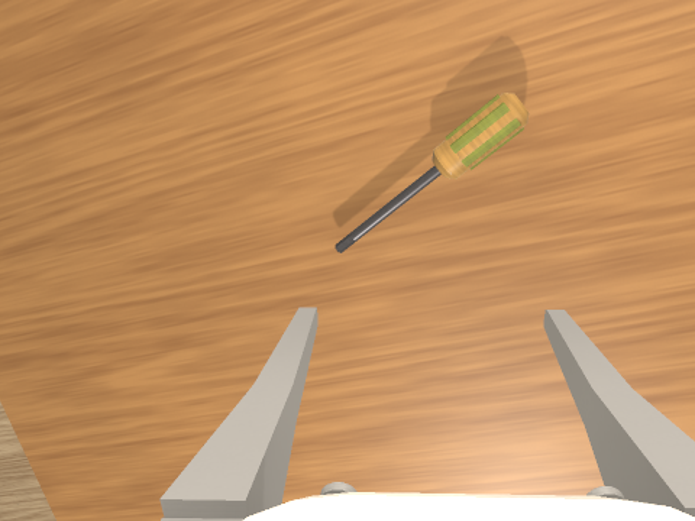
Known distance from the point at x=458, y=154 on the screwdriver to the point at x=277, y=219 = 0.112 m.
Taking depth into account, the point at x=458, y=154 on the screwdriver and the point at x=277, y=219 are 0.112 m apart.
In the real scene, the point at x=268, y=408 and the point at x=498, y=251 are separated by 0.188 m, point to point.
